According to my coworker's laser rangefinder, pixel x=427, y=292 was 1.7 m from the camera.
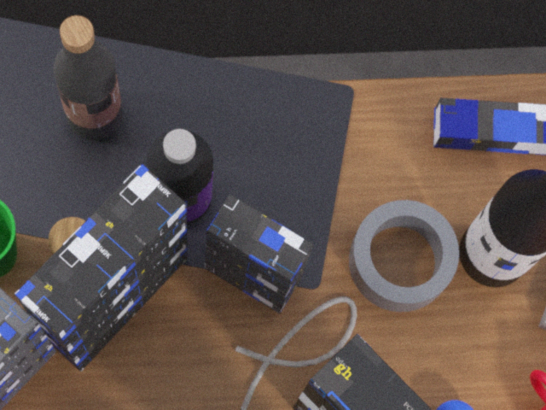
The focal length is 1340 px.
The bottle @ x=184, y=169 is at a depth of 1.58 m.
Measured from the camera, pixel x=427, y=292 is 1.7 m away.
